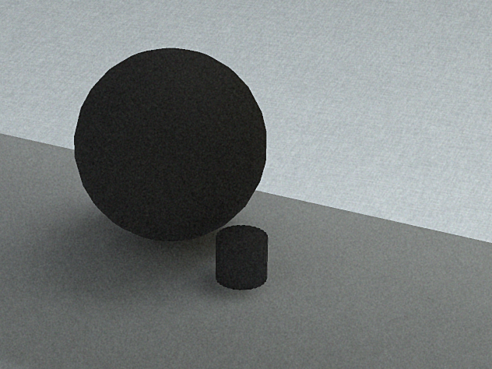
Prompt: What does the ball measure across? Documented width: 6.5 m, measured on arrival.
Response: Roughly 6.5 cm. The 6.5 m figure must have the wrong number or unit.

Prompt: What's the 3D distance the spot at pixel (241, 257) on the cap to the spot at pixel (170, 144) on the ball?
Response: Around 4.4 cm, point to point.

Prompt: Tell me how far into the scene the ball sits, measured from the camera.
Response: It's about 65.6 cm away.

